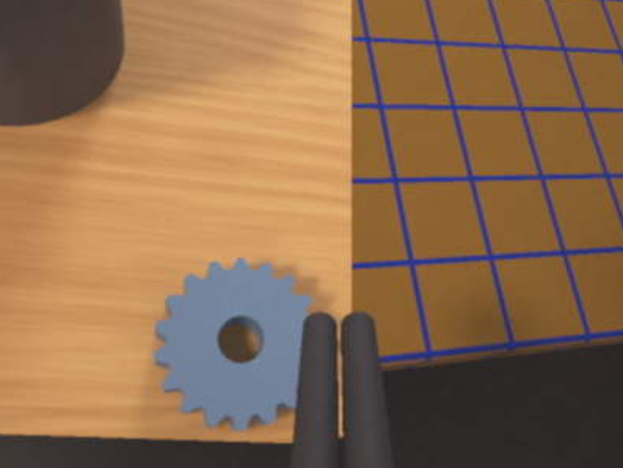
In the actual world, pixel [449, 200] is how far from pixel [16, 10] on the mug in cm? Around 18.3 cm.
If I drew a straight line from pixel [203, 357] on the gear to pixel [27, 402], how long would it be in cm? It comes to 5.9 cm.
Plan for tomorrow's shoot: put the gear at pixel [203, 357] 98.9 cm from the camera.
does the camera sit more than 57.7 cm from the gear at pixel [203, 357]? nope
